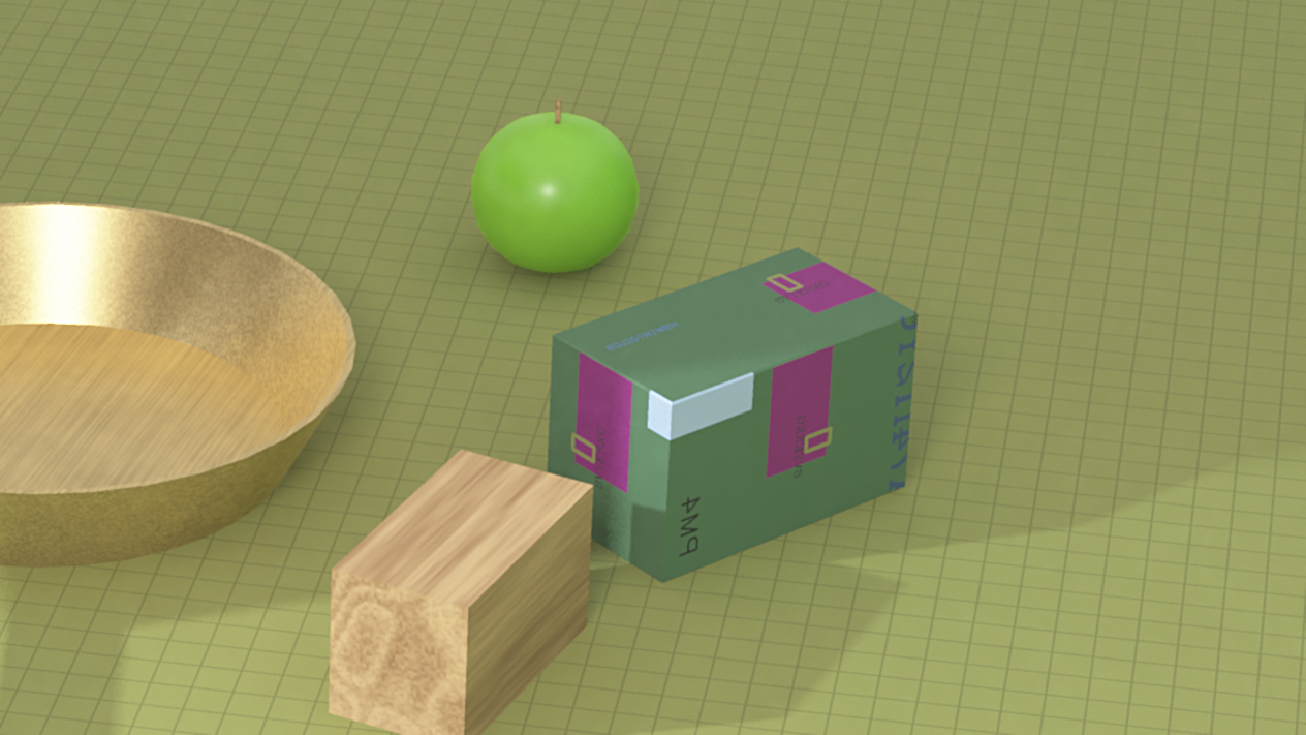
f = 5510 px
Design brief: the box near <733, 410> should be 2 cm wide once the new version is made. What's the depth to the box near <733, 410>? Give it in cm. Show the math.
Real size: about 10.2 cm
Opposite edges: (693, 284), (783, 535)
Size in pixels = sqrt((783 - 693)^2 + (535 - 284)^2) = 267 px
Depth = focal length * real size / size in pixels = 5510 * 10.2 / 267 = 210.5 cm
